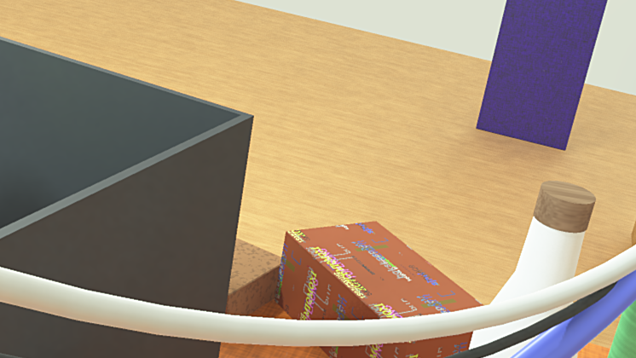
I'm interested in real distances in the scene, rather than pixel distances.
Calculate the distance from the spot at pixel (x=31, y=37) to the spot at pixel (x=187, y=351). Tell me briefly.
3.724 metres or so.
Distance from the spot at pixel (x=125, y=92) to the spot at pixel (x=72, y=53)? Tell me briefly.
Close to 3.507 metres.
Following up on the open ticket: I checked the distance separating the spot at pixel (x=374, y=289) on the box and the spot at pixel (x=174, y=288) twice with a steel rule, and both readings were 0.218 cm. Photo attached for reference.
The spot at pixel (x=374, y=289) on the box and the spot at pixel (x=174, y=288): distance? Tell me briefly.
That 0.218 cm doesn't fit this picture. I'd estimate 0.218 metres.
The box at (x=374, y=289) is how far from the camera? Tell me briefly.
Roughly 0.723 metres.
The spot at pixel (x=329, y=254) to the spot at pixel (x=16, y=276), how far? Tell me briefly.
I'd say 0.586 metres.
